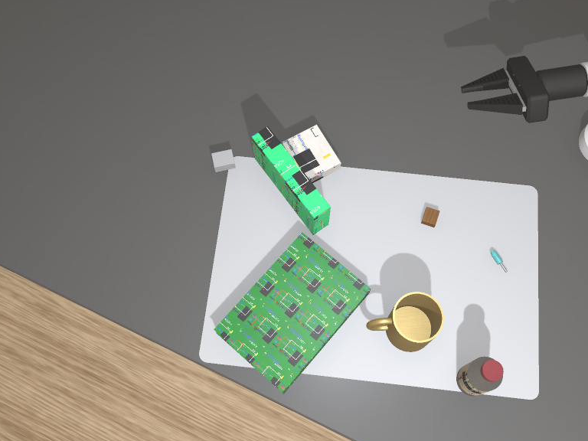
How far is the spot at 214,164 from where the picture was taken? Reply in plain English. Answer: The spot at 214,164 is at a depth of 121.6 cm.
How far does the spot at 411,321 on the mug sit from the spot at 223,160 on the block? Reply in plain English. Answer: Going straight from the spot at 223,160 on the block to the spot at 411,321 on the mug covers 42.9 cm.
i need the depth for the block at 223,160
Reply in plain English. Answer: The distance from the camera to the block at 223,160 is 121.9 cm.
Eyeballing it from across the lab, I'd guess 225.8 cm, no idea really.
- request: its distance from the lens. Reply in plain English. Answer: The z-distance from the camera to the block at 223,160 is 121.9 cm.
